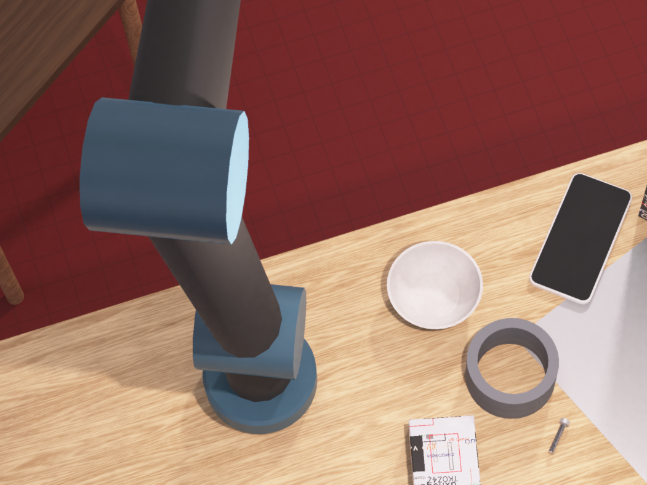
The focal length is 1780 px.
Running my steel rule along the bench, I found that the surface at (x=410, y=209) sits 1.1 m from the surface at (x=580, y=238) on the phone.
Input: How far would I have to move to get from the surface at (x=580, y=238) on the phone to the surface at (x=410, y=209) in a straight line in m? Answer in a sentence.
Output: The surface at (x=580, y=238) on the phone and the surface at (x=410, y=209) are 1.1 m apart.
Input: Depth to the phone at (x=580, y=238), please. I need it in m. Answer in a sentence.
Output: Relative to the camera, the phone at (x=580, y=238) sits at a depth of 2.35 m.
